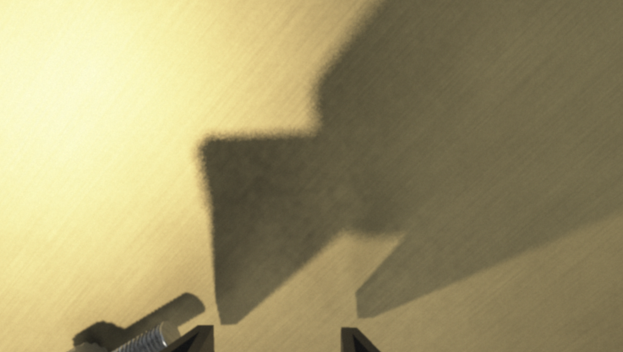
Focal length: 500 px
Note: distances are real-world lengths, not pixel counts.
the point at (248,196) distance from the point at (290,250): 1.8 centimetres
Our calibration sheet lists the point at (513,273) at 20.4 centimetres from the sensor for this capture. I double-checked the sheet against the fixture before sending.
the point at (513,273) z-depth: 20.4 centimetres
